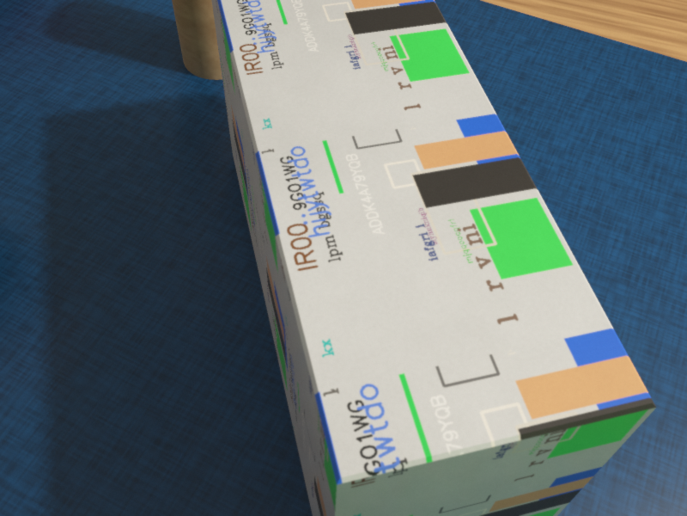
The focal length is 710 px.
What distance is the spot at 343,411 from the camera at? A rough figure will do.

14 centimeters.

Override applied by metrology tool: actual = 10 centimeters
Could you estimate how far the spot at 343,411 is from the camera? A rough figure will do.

10 centimeters.

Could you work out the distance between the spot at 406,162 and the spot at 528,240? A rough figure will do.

3 centimeters.

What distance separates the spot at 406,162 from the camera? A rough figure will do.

13 centimeters.

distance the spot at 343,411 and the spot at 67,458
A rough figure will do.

10 centimeters.

